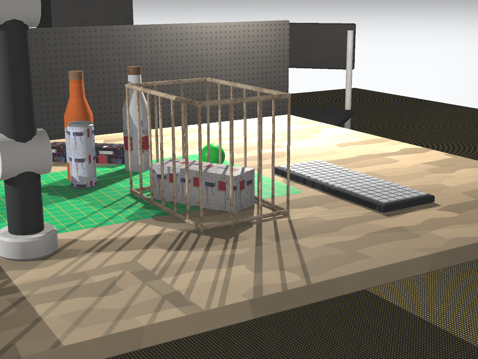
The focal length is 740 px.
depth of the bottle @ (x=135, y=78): 5.3 feet.
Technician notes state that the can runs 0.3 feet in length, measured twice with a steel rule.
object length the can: 0.3 feet.
